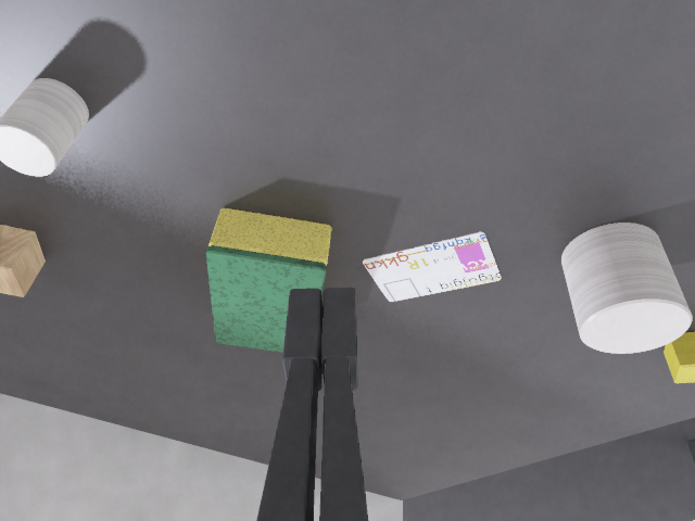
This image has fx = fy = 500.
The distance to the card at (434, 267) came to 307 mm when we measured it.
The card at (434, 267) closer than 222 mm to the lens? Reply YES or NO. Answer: NO
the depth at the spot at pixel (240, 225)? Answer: 273 mm
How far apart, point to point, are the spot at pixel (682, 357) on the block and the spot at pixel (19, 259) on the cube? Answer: 422 mm
